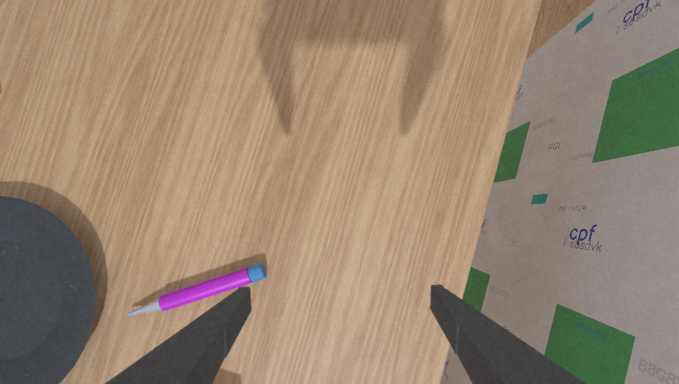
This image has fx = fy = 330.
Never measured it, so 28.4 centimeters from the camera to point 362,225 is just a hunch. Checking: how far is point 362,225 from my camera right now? Roughly 28.6 centimeters.
